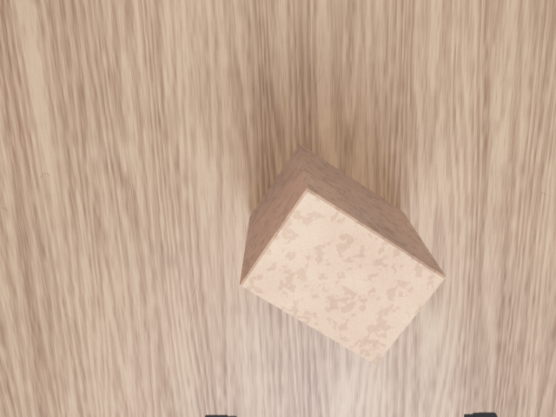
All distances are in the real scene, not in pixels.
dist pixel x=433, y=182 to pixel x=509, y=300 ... 79 mm.
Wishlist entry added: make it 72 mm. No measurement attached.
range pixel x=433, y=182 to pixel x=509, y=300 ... 79 mm.
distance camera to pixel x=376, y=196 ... 286 mm.
